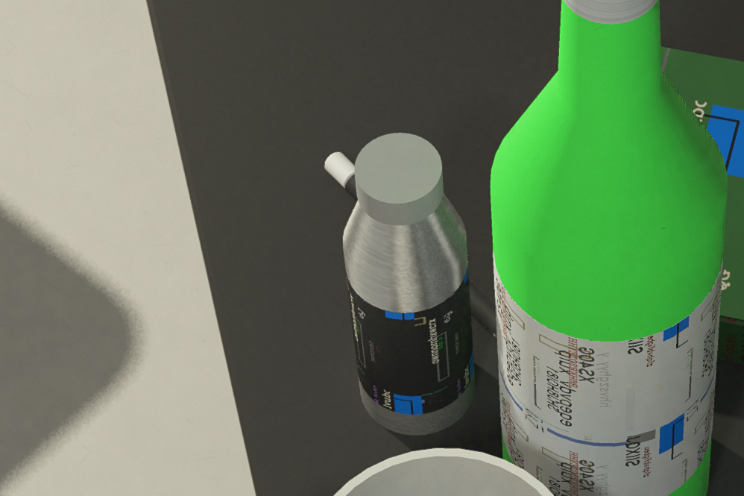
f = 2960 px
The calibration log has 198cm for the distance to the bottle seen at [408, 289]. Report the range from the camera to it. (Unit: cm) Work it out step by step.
Depth ≈ 198.0 cm, as given
There's nothing to calculate: the depth is 198.0 cm.
